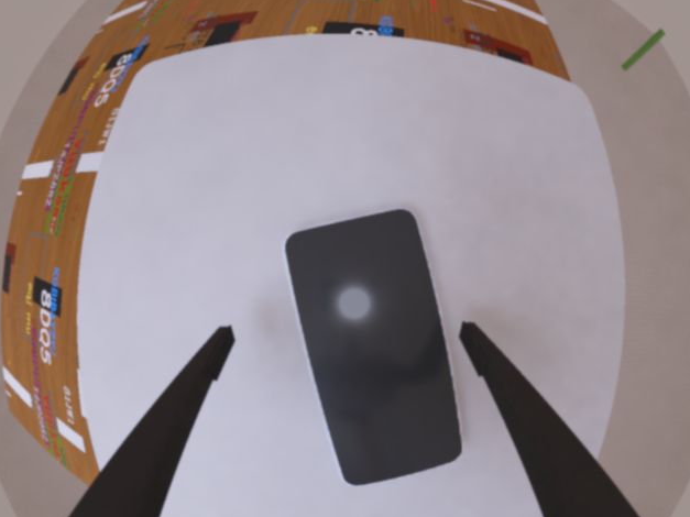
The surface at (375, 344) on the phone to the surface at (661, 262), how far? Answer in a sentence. The 3D distance between the surface at (375, 344) on the phone and the surface at (661, 262) comes to 223.2 centimeters.
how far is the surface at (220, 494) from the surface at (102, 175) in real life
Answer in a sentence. Between the surface at (102, 175) and the surface at (220, 494), the distance is 25.5 centimeters.
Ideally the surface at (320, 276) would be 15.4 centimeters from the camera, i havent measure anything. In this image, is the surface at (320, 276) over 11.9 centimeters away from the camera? Yes
